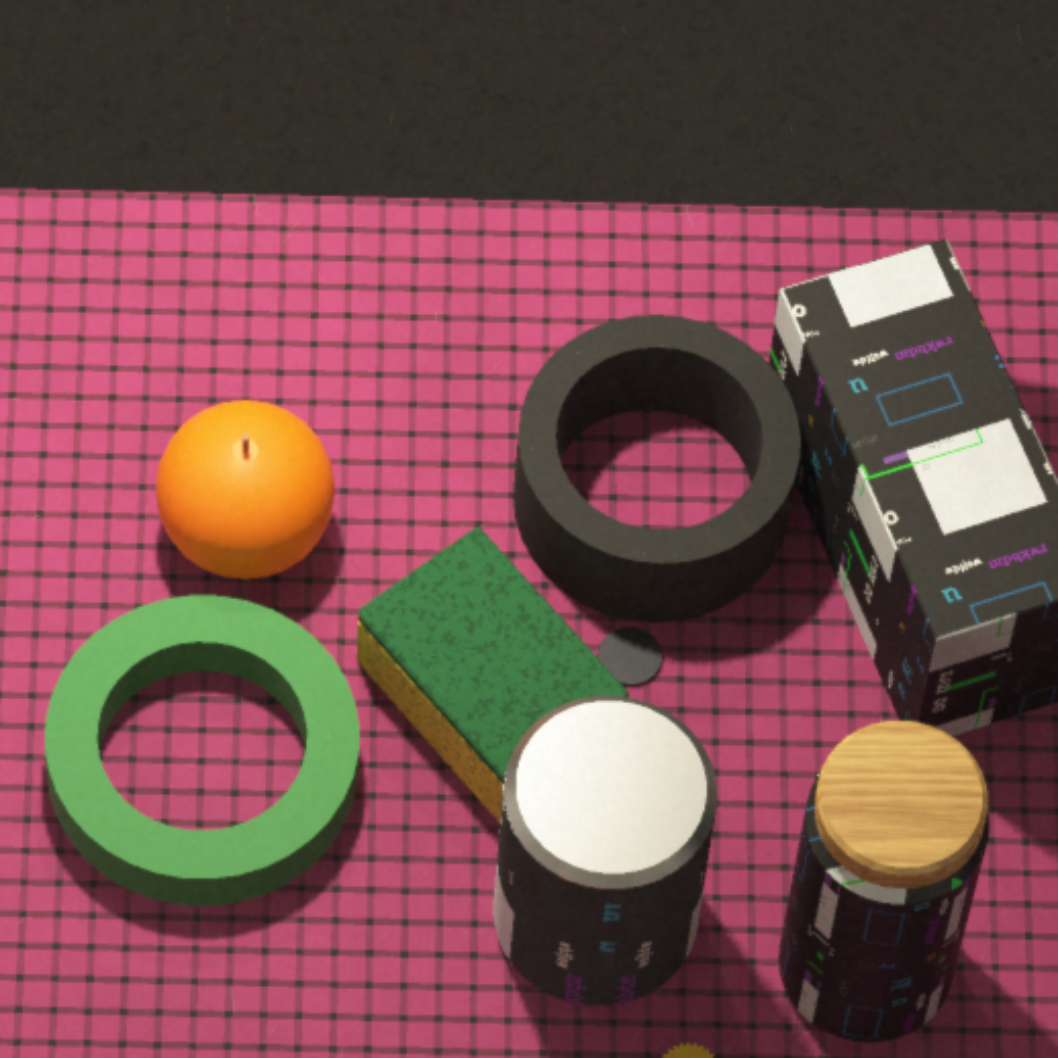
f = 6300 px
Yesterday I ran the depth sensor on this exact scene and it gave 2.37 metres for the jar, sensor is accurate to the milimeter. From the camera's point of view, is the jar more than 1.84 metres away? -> Yes
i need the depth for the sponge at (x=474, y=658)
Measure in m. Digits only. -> 2.53
